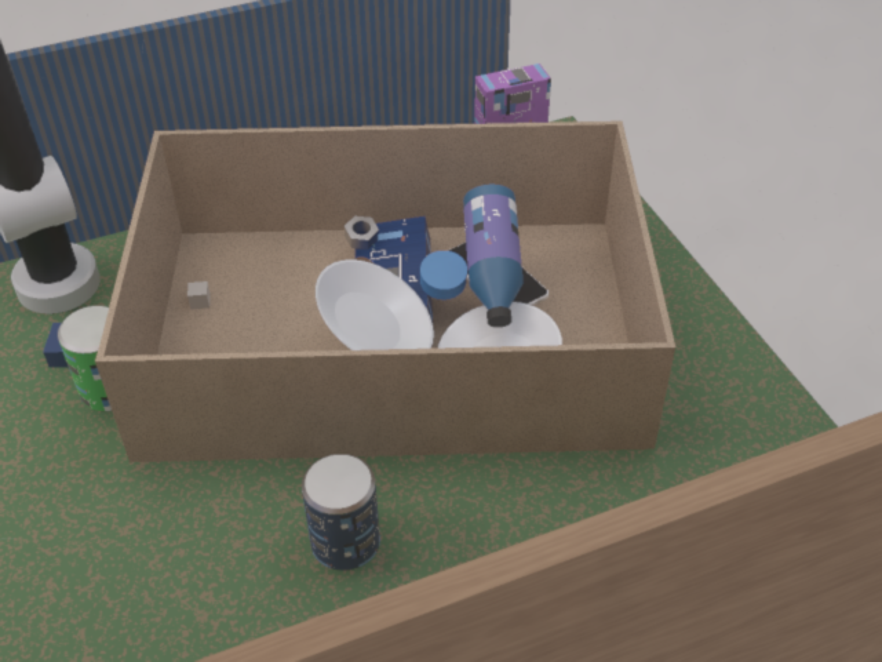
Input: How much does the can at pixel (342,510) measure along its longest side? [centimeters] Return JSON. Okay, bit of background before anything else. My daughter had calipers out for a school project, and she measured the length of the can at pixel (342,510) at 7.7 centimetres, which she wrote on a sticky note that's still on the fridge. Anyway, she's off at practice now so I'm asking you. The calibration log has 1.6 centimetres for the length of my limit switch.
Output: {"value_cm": 7.7}
